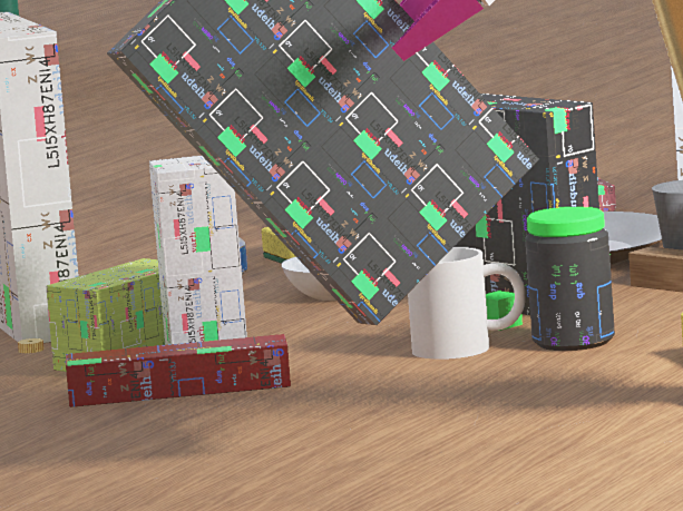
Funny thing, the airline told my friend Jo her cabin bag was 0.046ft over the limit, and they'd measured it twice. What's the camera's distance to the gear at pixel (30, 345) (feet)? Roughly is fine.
11ft
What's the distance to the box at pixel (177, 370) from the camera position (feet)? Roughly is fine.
10ft
